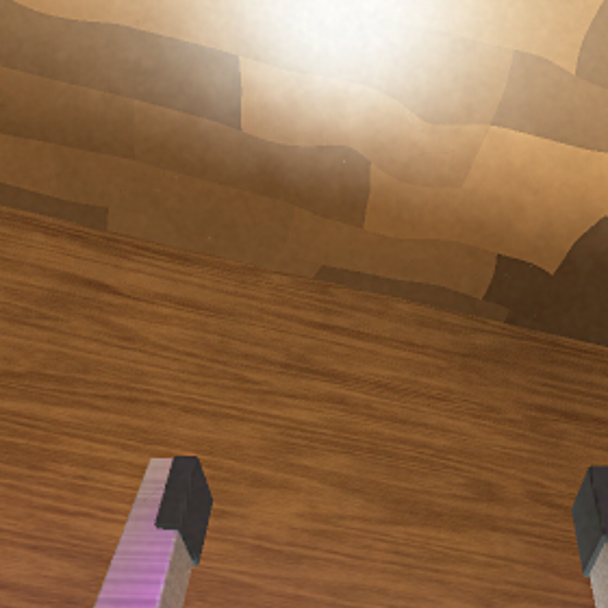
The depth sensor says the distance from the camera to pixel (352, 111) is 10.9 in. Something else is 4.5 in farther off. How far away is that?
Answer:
15.4 in.
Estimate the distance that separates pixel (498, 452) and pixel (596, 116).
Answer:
5.6 in.
